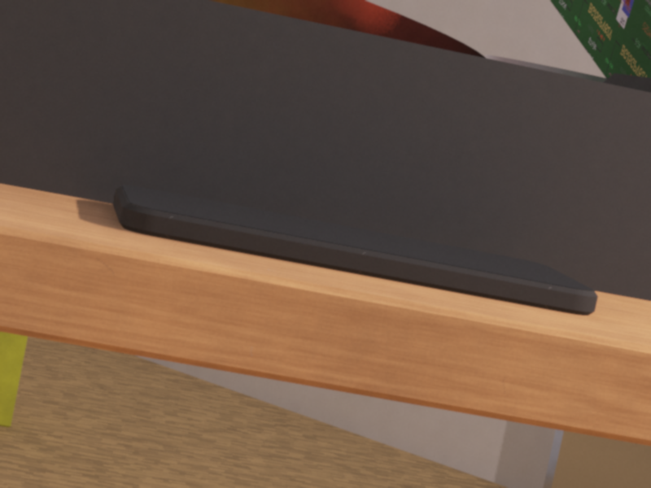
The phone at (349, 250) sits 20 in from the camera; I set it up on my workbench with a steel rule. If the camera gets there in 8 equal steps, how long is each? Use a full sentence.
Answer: Going by the figure you gave, it's 2.5 in.
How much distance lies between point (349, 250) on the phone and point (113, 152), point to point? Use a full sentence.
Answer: The 3D distance between point (349, 250) on the phone and point (113, 152) comes to 3.7 in.
